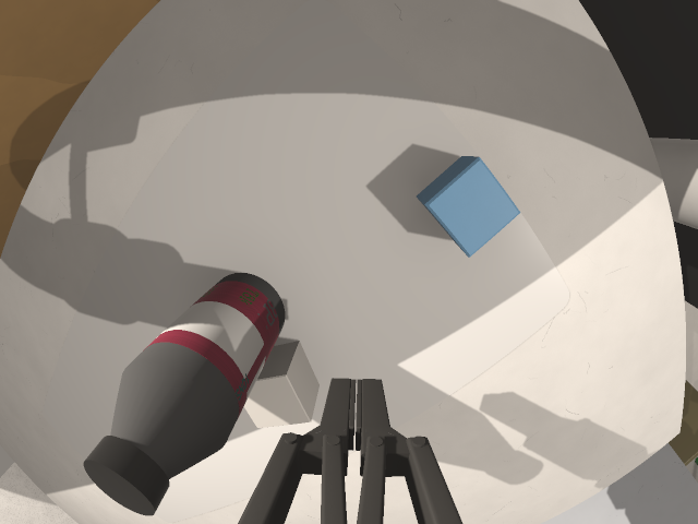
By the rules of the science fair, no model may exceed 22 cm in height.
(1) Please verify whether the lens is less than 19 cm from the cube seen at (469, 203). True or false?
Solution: True
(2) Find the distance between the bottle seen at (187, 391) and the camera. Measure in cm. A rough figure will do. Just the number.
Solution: 11
